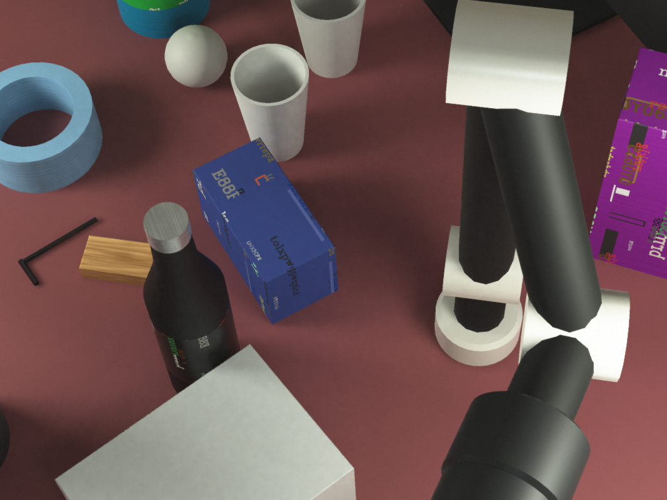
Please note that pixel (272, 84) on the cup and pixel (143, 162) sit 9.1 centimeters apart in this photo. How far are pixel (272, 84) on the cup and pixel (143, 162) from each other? 9.1 centimeters
